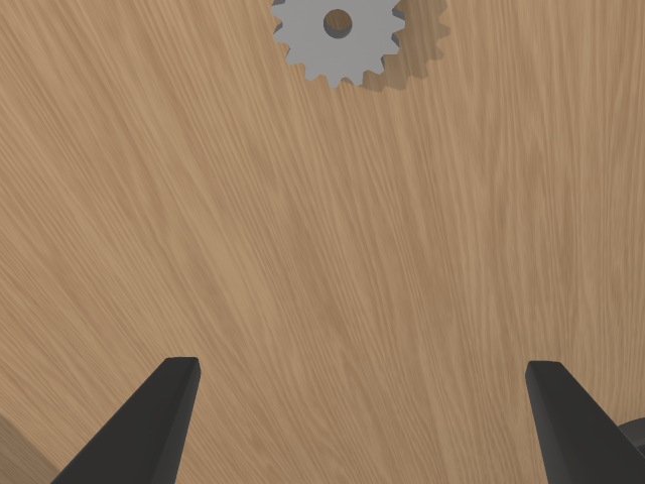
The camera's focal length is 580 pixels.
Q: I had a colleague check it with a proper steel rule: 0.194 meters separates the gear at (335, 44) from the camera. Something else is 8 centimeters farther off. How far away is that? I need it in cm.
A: 27.4
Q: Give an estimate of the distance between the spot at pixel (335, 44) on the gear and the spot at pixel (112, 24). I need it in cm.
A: 7.8
